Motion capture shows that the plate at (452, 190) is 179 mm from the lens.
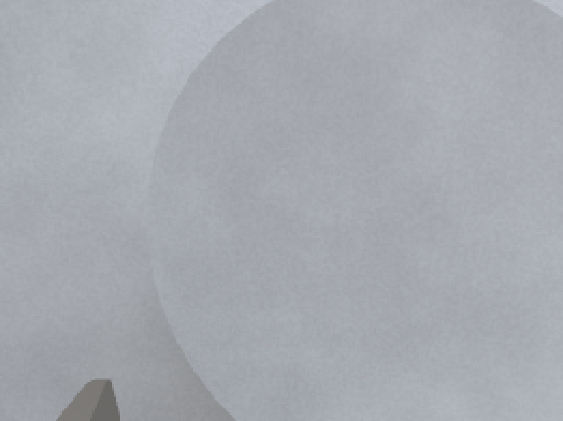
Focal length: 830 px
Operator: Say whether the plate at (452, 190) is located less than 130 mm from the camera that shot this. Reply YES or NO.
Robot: NO
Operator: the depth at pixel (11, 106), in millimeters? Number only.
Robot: 200
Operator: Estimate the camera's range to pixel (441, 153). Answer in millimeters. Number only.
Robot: 178
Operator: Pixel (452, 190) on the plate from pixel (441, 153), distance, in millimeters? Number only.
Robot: 8
